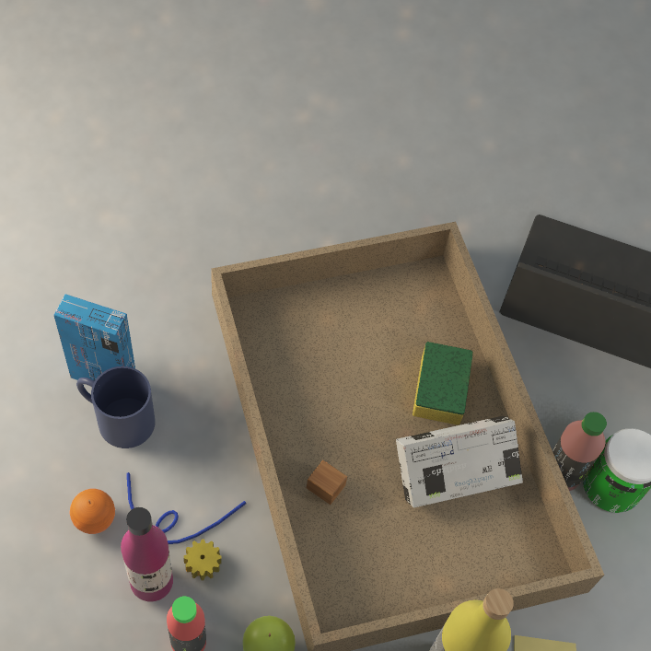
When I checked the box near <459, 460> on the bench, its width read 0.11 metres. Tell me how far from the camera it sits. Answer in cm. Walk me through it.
Actual span ≈ 11.0 cm (from the question)
Edge pixels: (452, 427), (467, 495)
Span in pixels = √((467 - 452)² + (495 - 427)²) = 70 px
Focal length ≈ 1080 px
Distance from the camera = focal length × actual span / span in pixels = 1080 × 11.0 / 70 = 169.7 cm
